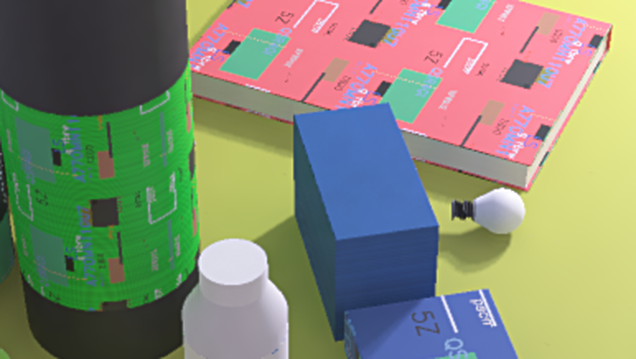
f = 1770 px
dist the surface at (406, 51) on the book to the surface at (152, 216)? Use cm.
27.2 cm

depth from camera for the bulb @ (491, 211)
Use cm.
92.2 cm

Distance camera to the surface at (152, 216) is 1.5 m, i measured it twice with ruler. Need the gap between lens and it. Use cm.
150 cm

